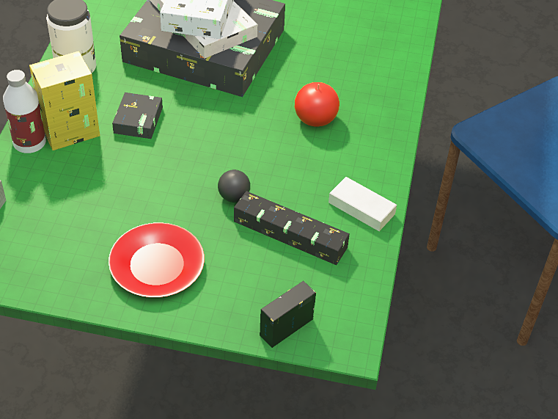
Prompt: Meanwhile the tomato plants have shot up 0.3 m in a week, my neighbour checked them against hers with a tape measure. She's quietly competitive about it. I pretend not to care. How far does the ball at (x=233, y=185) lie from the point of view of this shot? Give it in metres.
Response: 1.8

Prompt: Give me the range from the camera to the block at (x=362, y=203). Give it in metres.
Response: 1.8

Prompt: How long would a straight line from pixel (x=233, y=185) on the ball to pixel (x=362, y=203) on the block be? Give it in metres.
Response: 0.2

